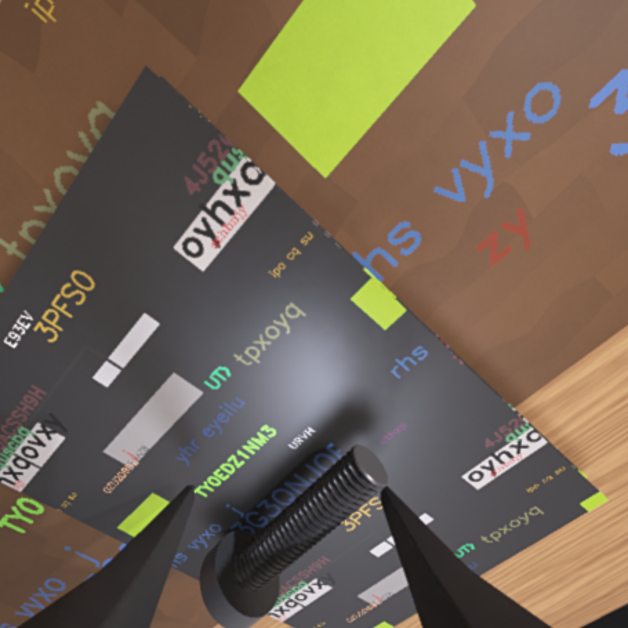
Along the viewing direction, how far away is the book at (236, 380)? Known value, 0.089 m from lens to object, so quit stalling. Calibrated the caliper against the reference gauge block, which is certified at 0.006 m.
0.089 m
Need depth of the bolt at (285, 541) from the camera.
0.091 m
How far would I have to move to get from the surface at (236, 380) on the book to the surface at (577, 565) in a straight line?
0.153 m
